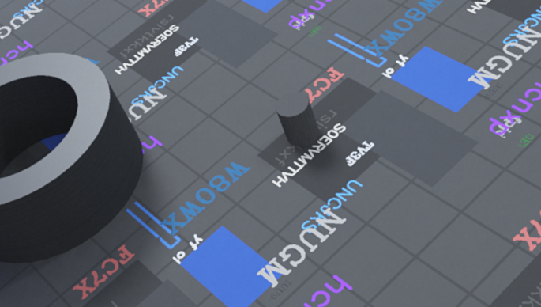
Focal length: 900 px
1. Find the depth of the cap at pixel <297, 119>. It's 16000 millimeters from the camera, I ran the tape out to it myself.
Roughly 469 millimeters. The 16000 millimeters figure must have the wrong number or unit.
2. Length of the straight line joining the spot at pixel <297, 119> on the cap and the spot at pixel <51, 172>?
127 millimeters.
